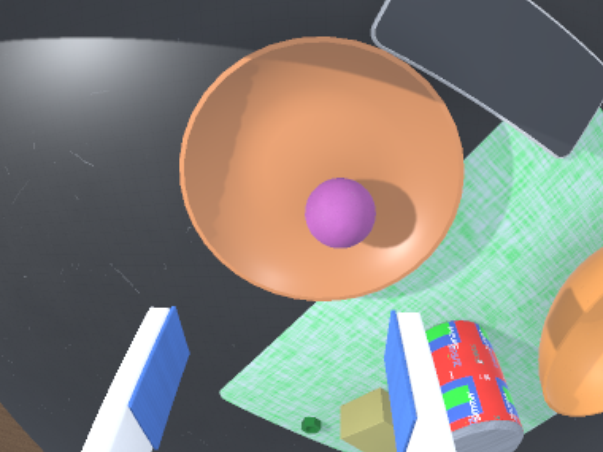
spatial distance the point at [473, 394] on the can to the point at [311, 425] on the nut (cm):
20
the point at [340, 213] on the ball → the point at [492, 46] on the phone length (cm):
14
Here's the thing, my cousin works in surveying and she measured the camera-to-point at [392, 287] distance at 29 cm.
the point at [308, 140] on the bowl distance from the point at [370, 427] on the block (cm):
26
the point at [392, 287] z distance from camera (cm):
29
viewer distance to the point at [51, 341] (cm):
36
